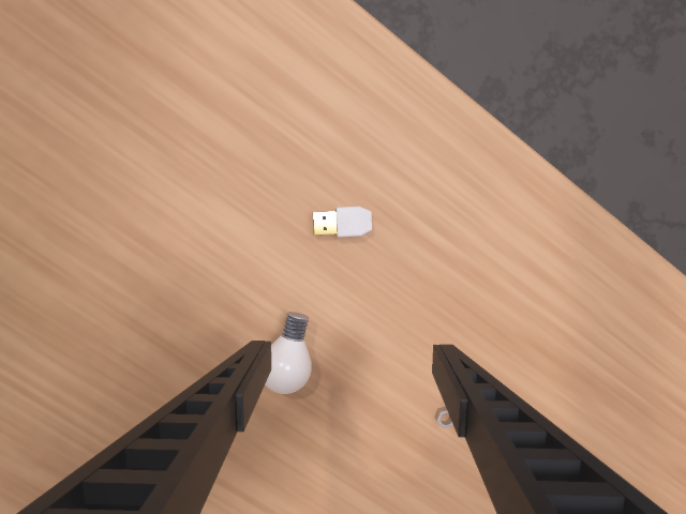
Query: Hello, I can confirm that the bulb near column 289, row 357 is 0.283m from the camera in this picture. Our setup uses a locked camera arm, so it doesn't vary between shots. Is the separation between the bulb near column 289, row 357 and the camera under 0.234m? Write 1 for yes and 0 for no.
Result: 0
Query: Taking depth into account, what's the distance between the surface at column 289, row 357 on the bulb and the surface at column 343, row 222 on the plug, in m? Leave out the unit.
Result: 0.096
